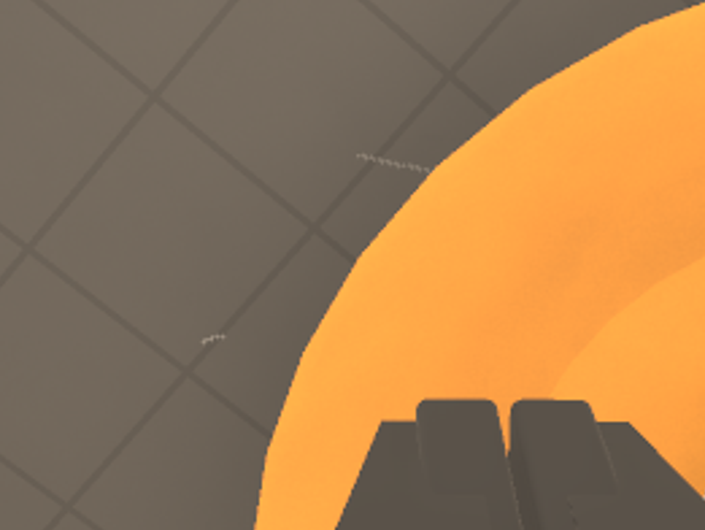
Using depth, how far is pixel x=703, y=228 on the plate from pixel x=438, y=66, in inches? 2.1 in.
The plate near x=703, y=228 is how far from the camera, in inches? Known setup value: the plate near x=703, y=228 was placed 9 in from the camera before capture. 9 in.
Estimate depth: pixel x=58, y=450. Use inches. 9.8 in.
